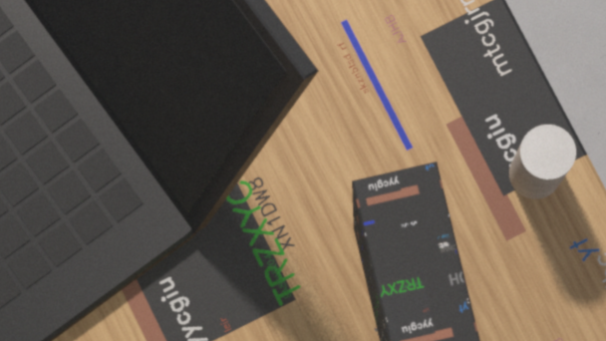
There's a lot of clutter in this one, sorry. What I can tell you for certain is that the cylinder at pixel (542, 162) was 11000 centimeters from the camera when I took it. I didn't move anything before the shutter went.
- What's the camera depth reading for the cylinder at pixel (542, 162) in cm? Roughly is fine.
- Roughly 96 centimeters. The 11000 centimeters figure must have the wrong number or unit.
